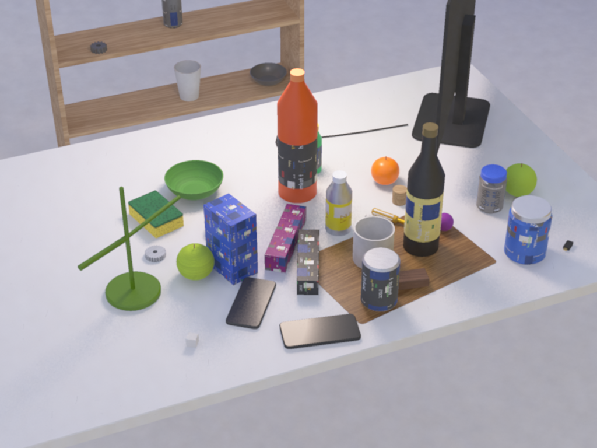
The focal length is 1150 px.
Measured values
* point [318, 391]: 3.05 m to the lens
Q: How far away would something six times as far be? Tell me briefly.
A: That comes to 18.3 m.
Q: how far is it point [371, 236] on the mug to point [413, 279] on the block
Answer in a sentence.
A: Taking depth into account, point [371, 236] on the mug and point [413, 279] on the block are 0.15 m apart.
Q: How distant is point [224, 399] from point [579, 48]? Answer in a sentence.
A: The direct distance between point [579, 48] and point [224, 399] works out to 2.89 m.
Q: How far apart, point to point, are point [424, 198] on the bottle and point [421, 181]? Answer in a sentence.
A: Between point [424, 198] on the bottle and point [421, 181], the distance is 0.04 m.
